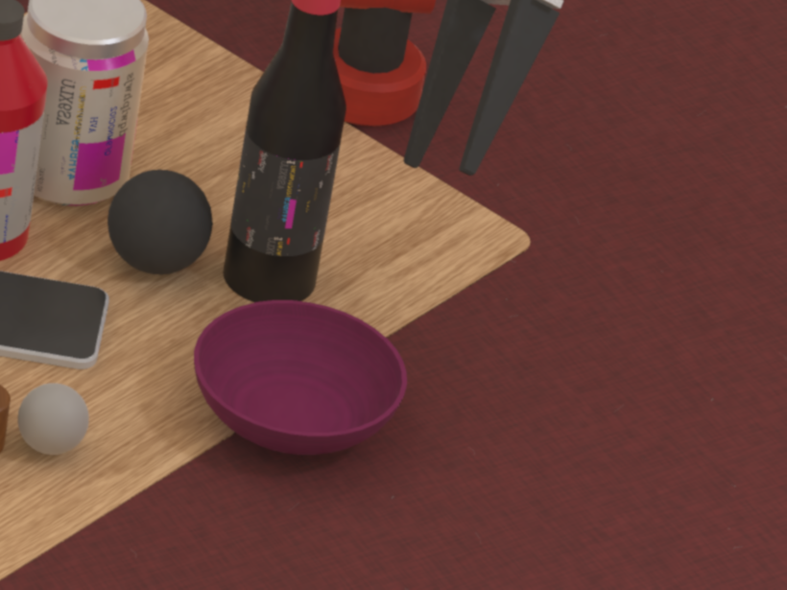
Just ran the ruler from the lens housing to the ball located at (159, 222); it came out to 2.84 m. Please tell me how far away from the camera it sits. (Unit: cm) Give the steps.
Depth ~ 284.0 cm, as given
No estimate is needed, so the answer is 284.0 cm.
